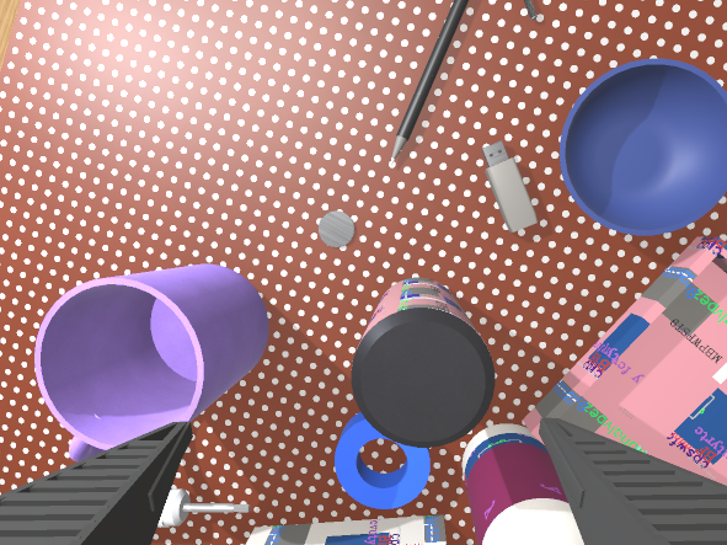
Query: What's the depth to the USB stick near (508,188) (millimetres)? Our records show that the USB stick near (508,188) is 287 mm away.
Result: 287
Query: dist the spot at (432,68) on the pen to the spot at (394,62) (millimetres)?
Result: 25
